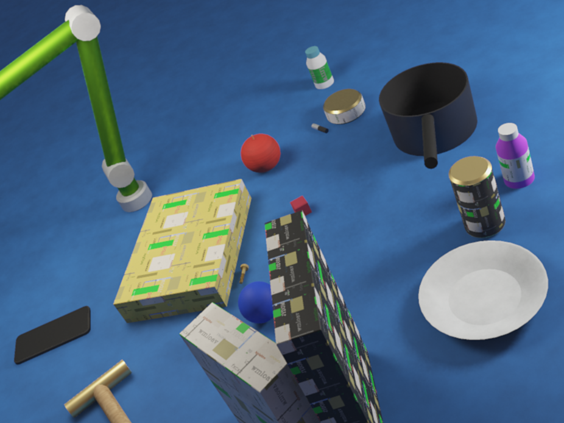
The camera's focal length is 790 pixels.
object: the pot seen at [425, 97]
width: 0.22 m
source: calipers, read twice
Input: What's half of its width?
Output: That would be 0.11 m.
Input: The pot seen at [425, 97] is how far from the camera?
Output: 2.17 m.
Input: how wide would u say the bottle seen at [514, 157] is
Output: 0.07 m
